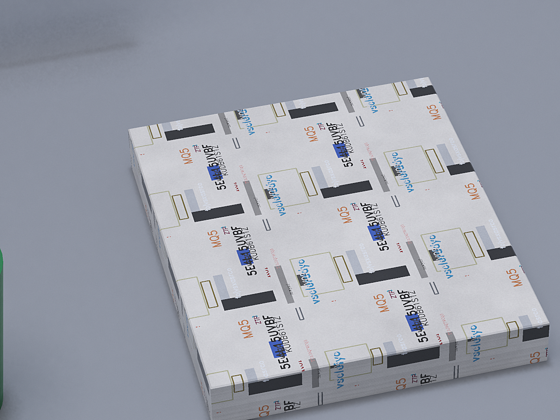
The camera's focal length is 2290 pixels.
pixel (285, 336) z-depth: 1.21 m
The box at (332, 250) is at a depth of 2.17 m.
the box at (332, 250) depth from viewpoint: 2.17 m
